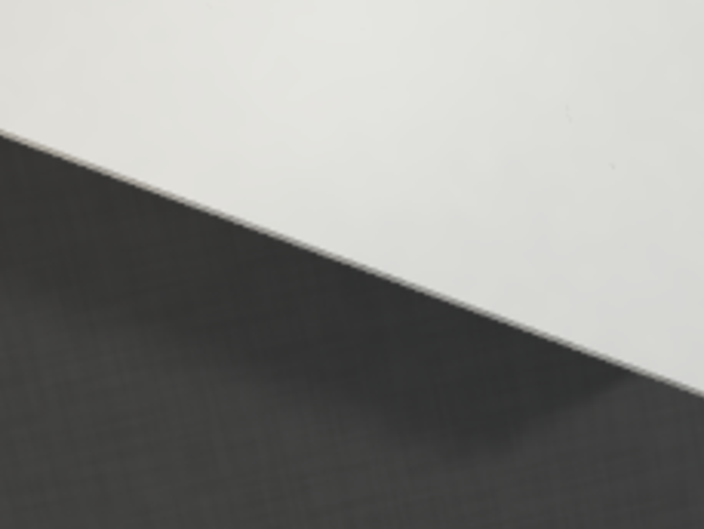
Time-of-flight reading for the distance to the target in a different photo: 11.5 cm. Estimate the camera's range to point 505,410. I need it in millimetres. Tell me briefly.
The camera is 172 mm from point 505,410.

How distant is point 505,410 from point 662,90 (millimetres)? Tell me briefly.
Around 57 mm, point to point.

